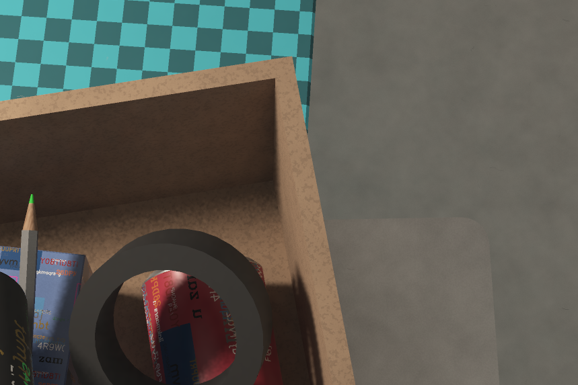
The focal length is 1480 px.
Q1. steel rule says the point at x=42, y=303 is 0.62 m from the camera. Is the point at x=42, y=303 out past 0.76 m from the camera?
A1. No

